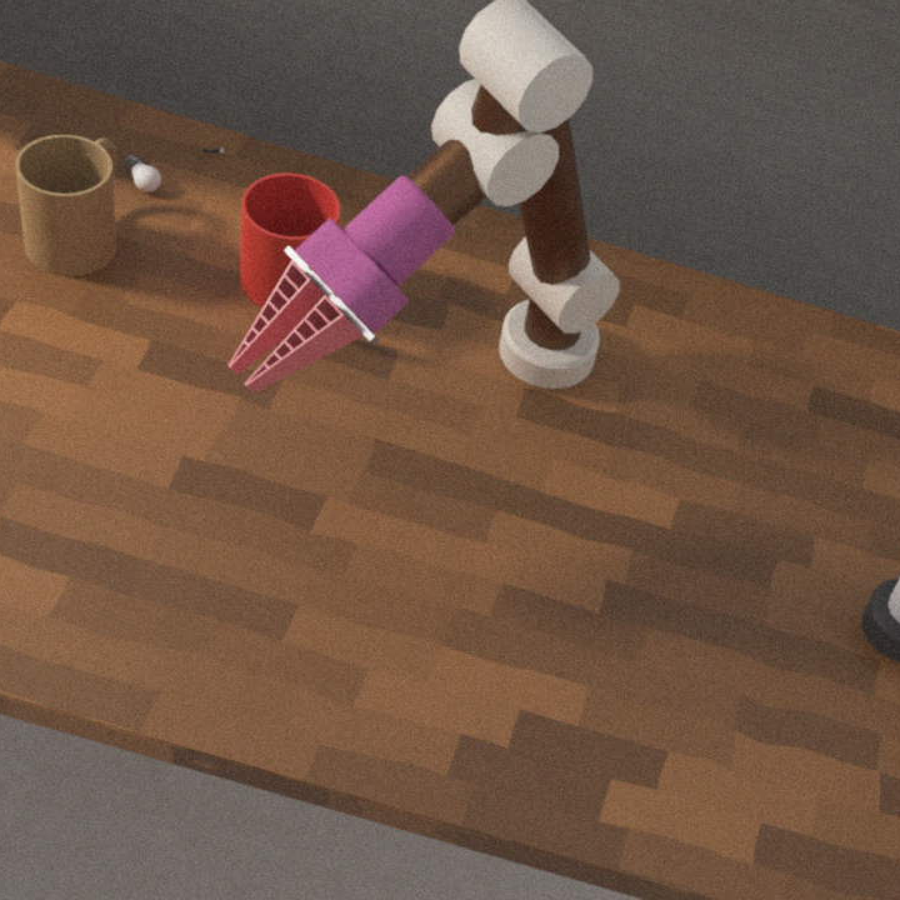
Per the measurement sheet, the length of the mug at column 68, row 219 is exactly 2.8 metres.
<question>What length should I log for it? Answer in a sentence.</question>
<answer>Roughly 0.12 metres. The 2.8 metres figure must have the wrong number or unit.</answer>
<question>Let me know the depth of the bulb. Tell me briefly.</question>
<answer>Roughly 1.56 metres from the viewpoint.</answer>
